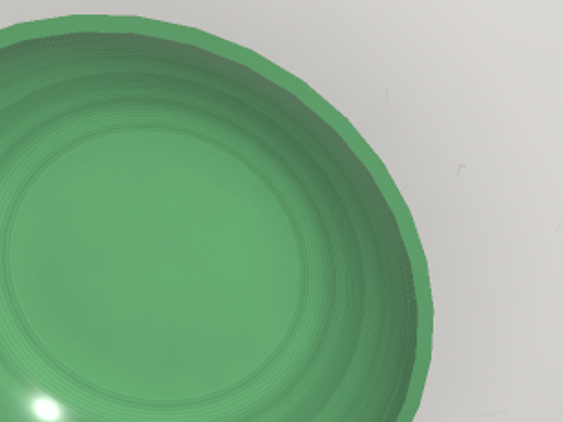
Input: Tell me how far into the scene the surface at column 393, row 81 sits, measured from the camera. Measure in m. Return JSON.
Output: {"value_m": 0.204}
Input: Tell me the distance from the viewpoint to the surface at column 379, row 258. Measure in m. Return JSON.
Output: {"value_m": 0.196}
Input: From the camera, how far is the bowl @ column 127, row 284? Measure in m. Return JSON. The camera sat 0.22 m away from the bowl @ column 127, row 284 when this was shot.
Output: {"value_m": 0.22}
